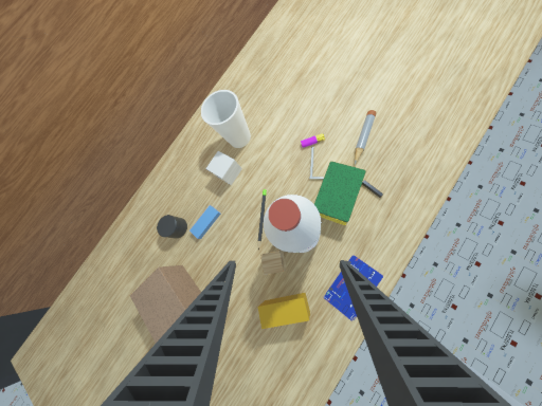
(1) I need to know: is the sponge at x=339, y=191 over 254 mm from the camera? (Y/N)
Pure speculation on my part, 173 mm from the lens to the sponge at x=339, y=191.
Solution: Y.
